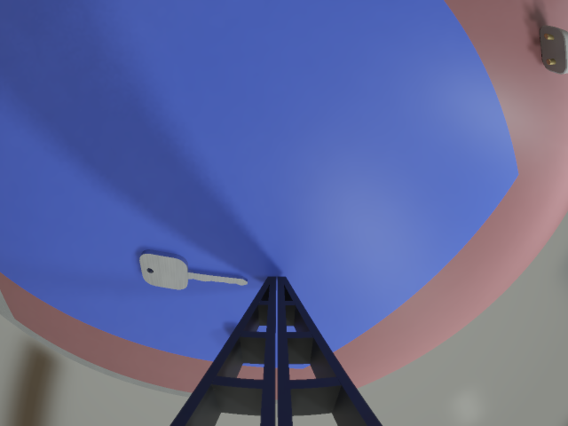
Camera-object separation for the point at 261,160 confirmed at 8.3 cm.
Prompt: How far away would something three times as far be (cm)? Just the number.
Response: 24.9

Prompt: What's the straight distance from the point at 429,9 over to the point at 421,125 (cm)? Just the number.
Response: 5.5

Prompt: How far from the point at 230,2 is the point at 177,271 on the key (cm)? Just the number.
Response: 11.8

